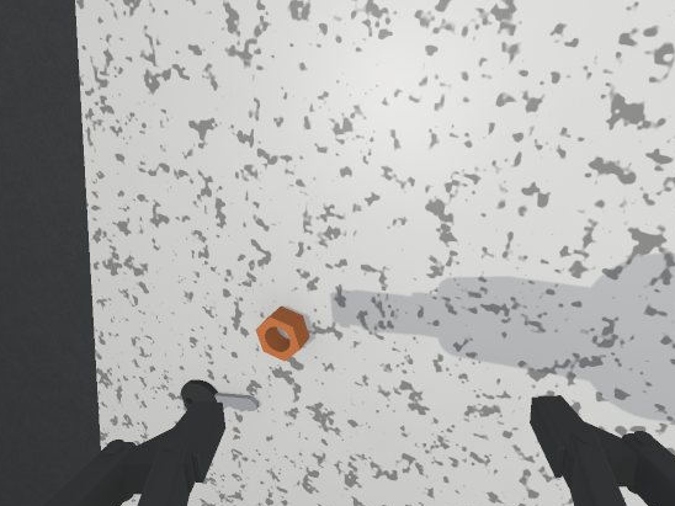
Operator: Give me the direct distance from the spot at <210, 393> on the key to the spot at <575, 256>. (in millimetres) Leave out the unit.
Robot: 188
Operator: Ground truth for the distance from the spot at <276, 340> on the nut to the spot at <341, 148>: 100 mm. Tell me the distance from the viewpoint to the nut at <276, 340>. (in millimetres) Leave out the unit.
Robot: 241
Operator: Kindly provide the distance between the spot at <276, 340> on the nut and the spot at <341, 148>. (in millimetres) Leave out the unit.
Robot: 100
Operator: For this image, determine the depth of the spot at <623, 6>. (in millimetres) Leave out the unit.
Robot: 141
